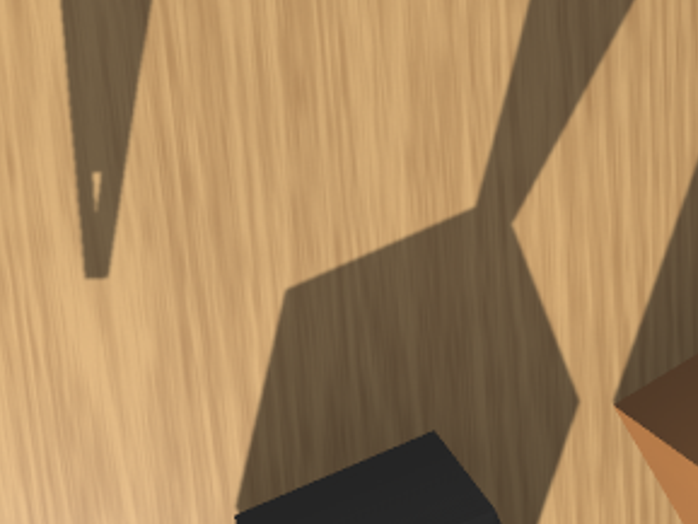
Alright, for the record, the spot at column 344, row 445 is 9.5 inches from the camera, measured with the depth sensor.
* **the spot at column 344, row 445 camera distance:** 9.5 inches
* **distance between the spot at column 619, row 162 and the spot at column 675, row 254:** 0.9 inches
